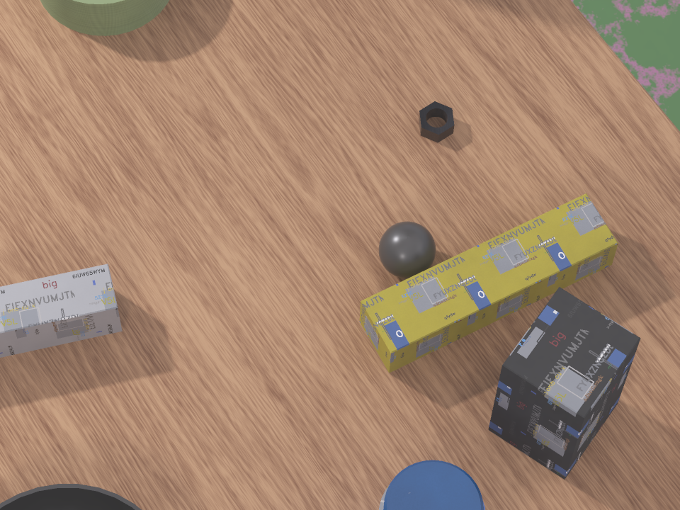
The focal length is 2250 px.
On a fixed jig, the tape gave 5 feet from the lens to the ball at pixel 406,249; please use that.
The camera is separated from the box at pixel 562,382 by 5 feet.
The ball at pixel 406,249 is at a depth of 5 feet.
